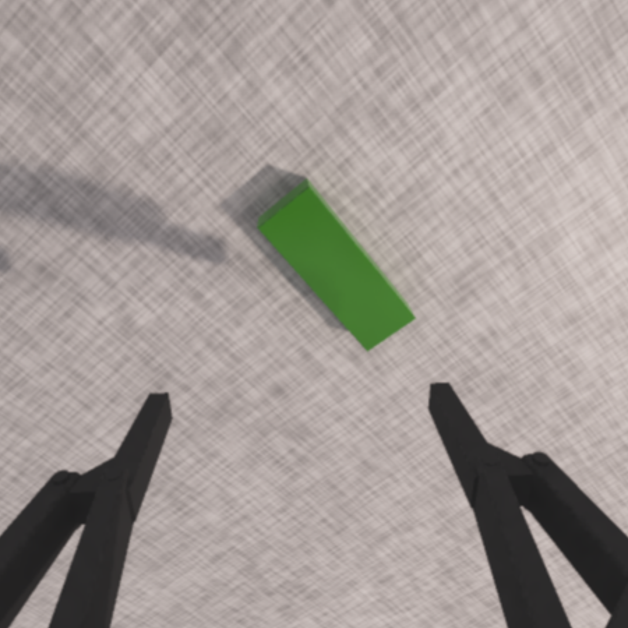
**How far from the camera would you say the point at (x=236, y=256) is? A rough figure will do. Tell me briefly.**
24 cm or so.

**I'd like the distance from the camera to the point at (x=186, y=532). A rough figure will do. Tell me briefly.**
About 33 cm.

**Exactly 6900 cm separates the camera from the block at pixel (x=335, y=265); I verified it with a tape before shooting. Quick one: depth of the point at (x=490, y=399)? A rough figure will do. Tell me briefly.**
30 cm or so.

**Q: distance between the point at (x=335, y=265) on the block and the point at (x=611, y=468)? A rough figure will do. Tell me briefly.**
~25 cm

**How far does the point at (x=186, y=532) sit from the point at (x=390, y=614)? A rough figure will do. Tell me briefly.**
~18 cm

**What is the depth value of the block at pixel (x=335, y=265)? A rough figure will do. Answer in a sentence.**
6900 cm can't be right. It looks like about 23 cm.

